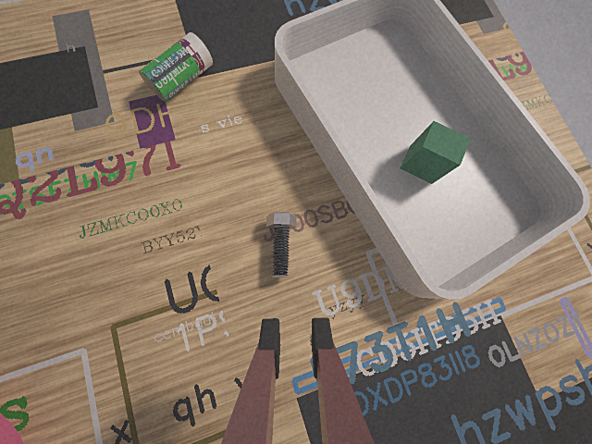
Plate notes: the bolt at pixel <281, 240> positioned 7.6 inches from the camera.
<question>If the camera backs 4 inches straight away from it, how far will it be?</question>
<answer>11.6 inches</answer>
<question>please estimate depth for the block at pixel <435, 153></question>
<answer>7.5 inches</answer>
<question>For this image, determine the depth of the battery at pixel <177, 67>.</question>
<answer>8.2 inches</answer>
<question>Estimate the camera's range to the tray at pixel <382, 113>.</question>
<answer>9.2 inches</answer>
